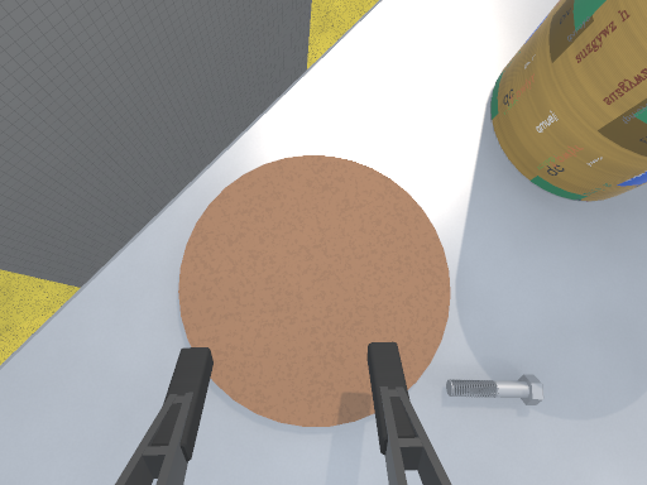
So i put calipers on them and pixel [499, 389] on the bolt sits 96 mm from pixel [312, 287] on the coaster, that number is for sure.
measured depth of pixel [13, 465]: 172 mm
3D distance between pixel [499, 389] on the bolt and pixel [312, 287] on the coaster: 96 mm
